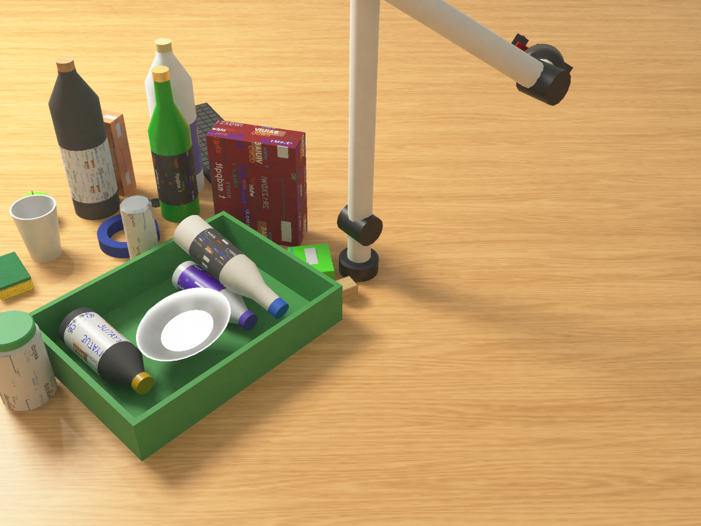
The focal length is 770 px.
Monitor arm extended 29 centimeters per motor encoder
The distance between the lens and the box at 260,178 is 137 centimeters.
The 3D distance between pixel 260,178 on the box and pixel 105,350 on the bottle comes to 41 centimeters.
